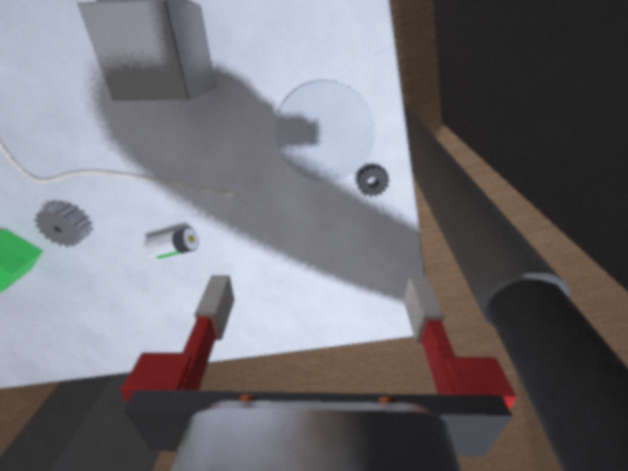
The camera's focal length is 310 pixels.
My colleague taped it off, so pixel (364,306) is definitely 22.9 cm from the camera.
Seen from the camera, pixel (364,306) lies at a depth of 22.9 cm.
